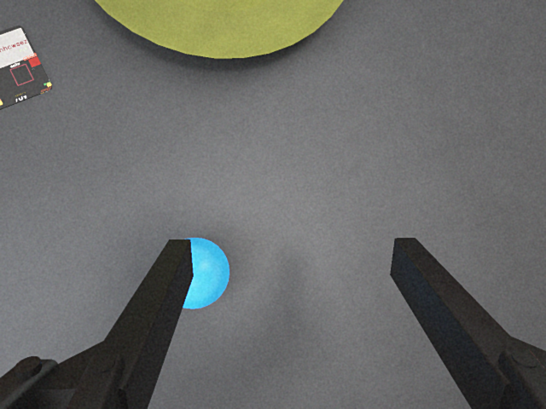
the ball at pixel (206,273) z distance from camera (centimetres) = 23
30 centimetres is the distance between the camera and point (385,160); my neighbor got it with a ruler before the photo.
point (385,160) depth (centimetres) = 30
